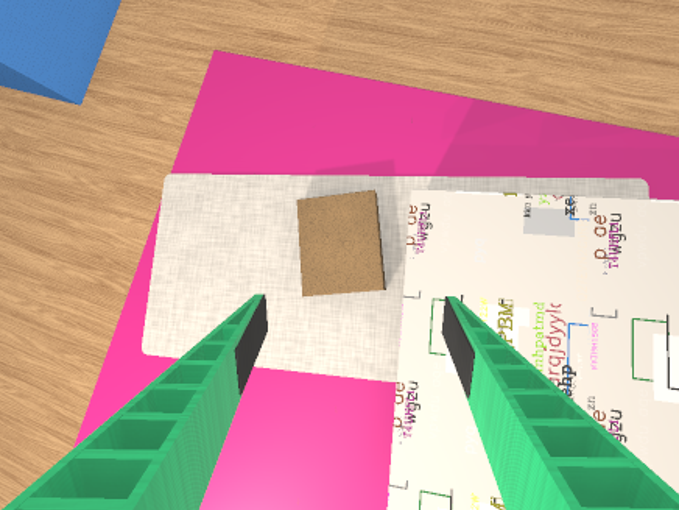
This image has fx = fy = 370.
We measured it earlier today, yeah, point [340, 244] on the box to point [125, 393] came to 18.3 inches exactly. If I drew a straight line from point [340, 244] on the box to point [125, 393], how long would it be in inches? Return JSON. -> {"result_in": 18.3}
